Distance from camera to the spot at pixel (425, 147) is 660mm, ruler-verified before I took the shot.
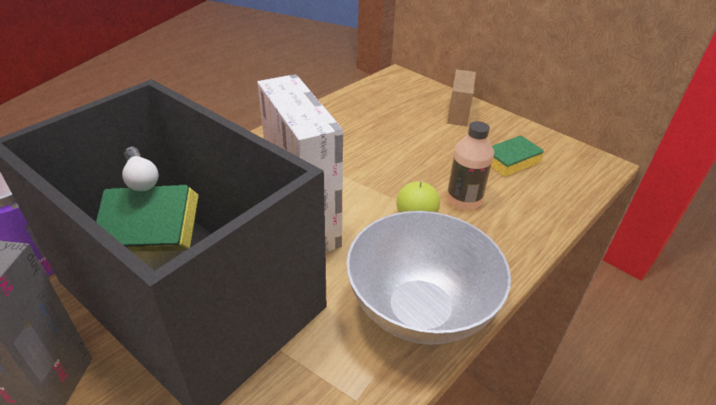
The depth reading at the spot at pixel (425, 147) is 660mm.
